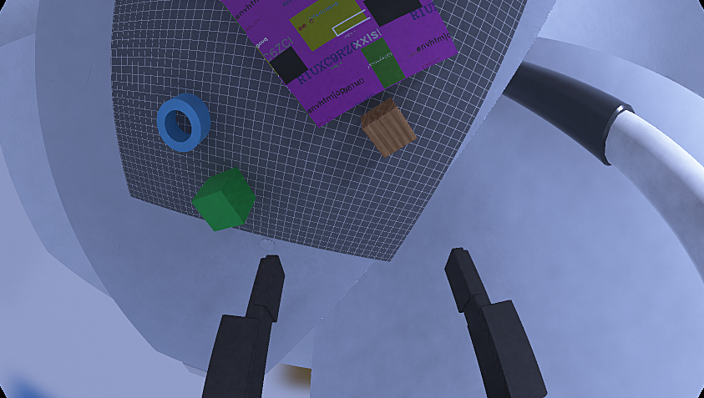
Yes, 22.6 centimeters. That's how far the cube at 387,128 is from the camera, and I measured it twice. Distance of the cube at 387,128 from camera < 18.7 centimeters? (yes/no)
no
